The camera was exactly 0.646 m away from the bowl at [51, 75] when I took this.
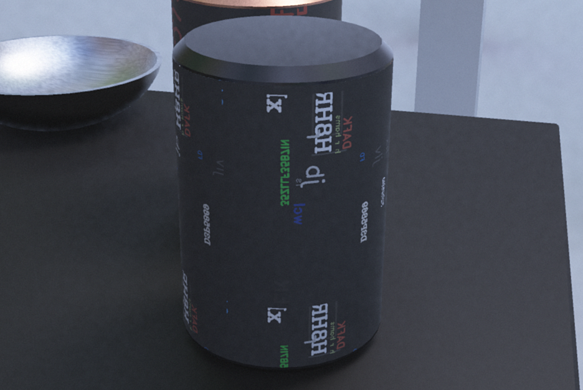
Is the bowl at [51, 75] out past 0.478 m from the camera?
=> yes
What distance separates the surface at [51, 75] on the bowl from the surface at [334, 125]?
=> 0.382 m
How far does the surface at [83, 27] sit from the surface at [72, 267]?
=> 3.603 m
